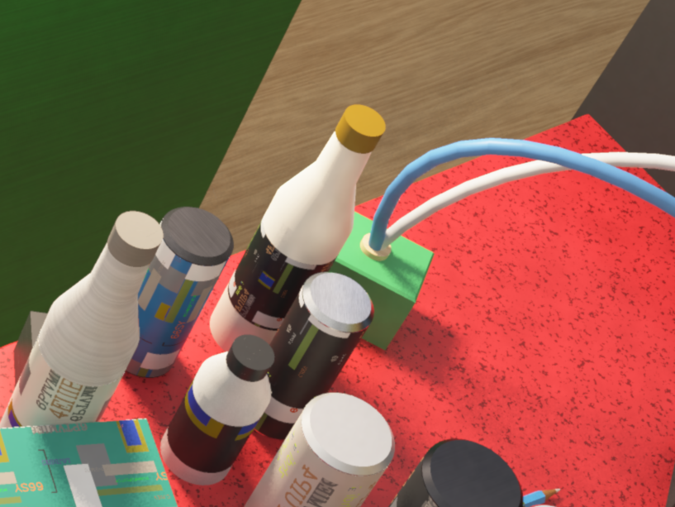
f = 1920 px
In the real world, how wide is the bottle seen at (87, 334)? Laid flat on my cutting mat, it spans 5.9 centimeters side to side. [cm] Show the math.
True size ≈ 5.9 cm (as stated)
Answer: 5.9 cm
